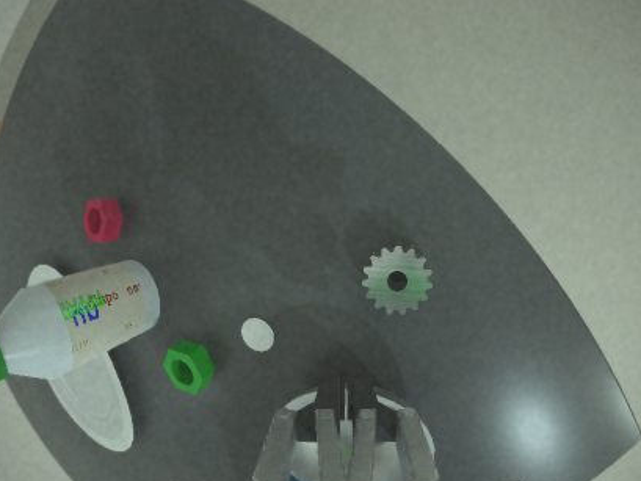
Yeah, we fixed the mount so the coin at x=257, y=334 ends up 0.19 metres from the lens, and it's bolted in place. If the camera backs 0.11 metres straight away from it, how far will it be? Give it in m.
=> 0.3 metres.
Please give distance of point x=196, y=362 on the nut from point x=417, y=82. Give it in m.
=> Around 0.965 metres.
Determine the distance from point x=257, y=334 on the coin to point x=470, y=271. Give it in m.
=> Around 0.137 metres.
